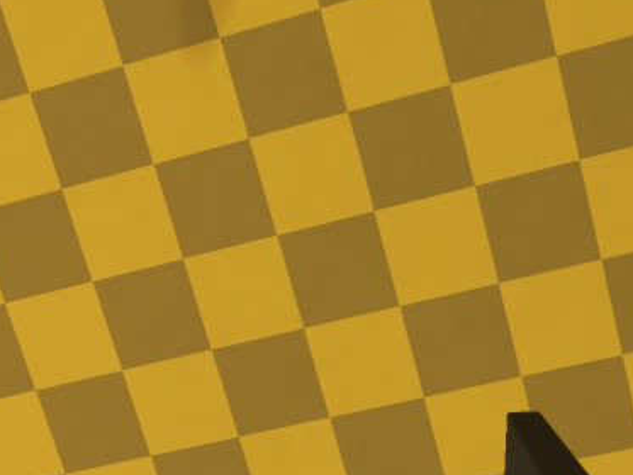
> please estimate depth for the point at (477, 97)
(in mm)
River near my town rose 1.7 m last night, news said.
around 174 millimeters
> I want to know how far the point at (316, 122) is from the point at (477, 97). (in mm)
around 31 millimeters
